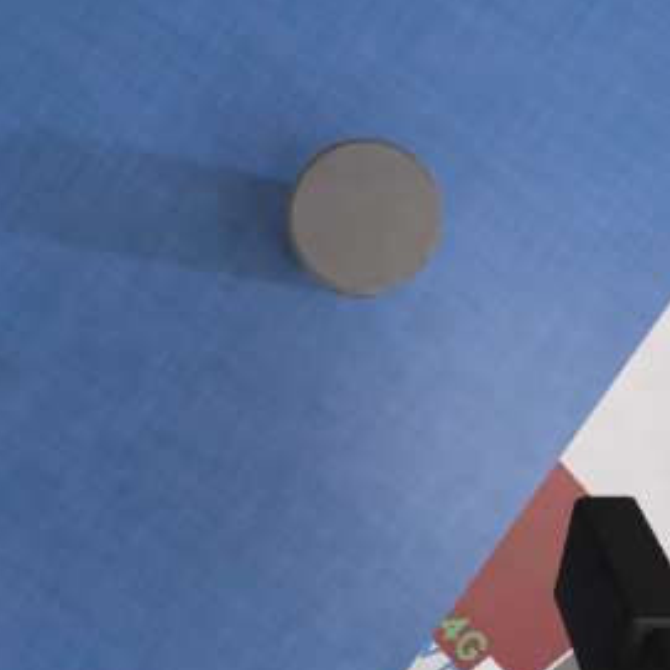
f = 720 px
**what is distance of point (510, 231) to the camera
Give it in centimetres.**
22.2

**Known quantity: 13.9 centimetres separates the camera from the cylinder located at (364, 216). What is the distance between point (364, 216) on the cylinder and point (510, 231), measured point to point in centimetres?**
9.6

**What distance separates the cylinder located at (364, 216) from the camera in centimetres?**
13.9

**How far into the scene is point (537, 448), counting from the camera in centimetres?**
22.4

